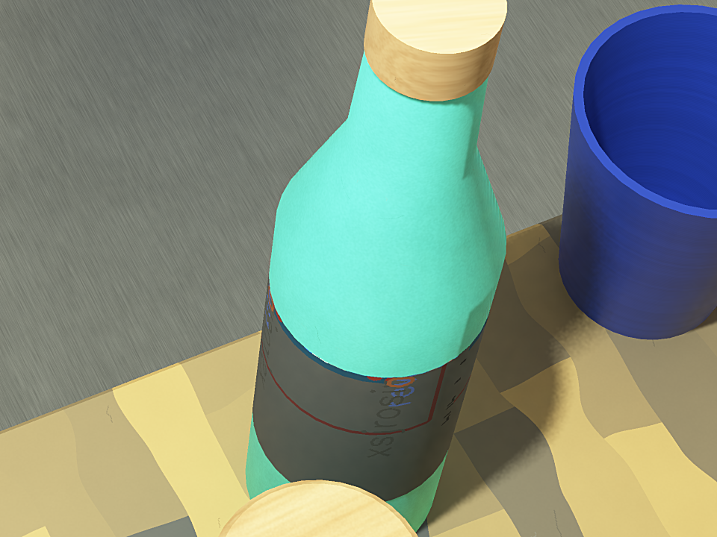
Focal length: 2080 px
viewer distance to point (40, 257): 57.3 in.
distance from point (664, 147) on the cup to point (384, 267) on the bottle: 8.4 in.
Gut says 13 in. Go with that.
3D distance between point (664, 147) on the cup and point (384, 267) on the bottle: 8.4 in.
